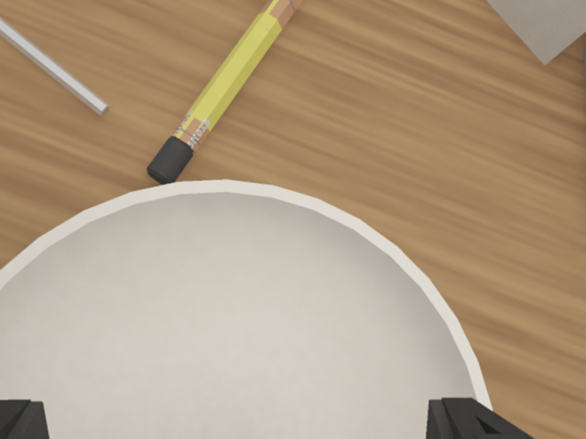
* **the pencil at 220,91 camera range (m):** 0.187
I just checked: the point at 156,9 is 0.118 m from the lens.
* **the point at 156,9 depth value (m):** 0.118
